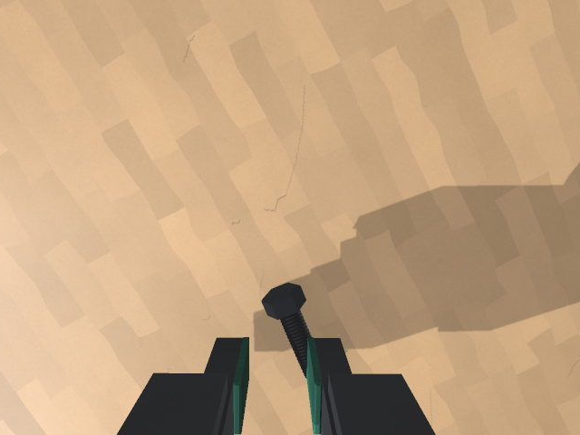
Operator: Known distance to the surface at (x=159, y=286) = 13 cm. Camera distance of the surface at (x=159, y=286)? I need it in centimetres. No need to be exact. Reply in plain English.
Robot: 13 cm, going by the figure you gave.
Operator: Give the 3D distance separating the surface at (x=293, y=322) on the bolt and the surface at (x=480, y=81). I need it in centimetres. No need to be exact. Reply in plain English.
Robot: It comes to 10 cm.
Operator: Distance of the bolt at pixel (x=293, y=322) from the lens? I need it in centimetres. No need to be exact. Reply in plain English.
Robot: 13 cm from the camera.
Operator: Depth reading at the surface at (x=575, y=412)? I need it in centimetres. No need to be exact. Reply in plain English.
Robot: The camera is 15 cm from the surface at (x=575, y=412).
